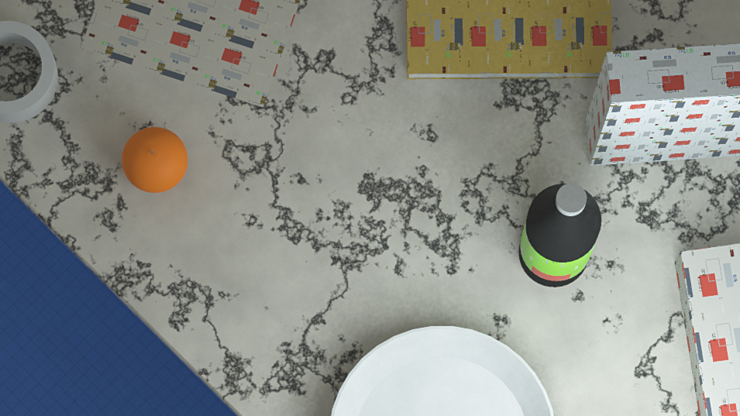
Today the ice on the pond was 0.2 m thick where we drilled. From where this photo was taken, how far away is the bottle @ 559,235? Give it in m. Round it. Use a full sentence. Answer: The bottle @ 559,235 sits 3.4 m from the camera.
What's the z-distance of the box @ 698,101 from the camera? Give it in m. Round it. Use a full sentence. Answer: The box @ 698,101 sits 3.4 m from the camera.
